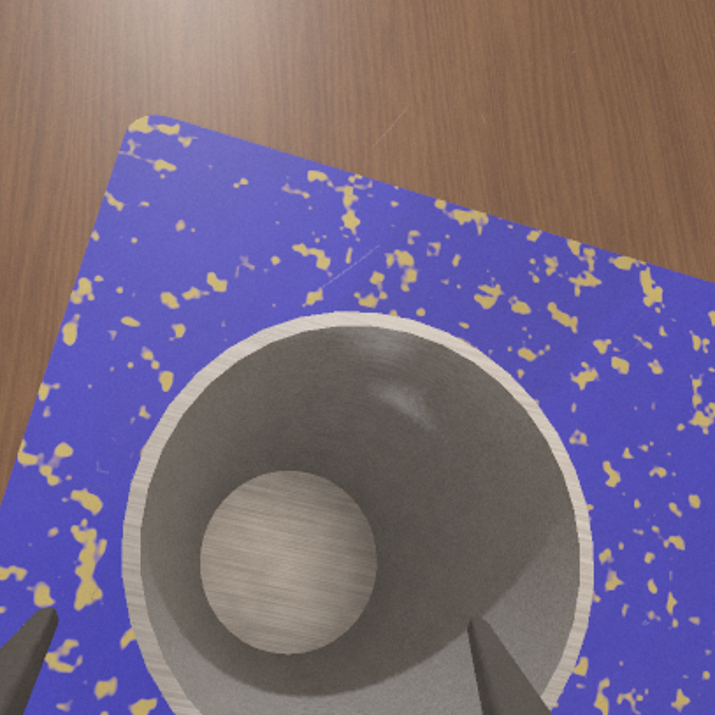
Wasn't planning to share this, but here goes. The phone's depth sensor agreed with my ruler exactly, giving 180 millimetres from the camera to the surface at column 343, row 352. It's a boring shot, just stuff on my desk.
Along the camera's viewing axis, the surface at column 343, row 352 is 180 millimetres out.
